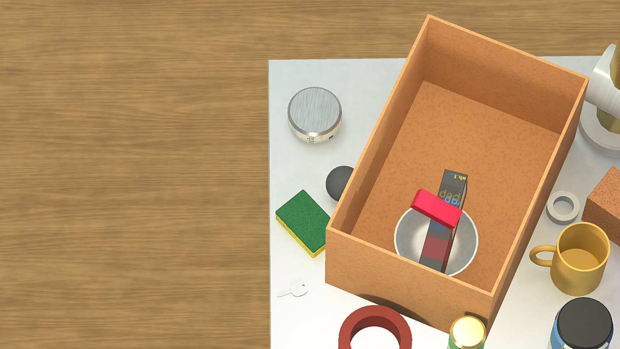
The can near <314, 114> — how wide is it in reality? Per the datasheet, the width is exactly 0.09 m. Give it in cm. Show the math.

Real size = 9.0 cm, as given
Answer: 9.0 cm
